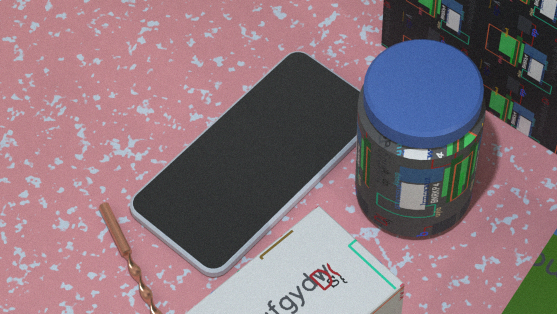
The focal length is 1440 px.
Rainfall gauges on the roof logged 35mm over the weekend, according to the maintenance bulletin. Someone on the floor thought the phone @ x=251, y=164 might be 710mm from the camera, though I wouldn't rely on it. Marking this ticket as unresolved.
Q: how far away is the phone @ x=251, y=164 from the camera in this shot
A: 873mm
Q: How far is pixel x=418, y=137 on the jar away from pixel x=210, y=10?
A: 237mm
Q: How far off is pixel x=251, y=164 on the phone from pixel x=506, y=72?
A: 162mm
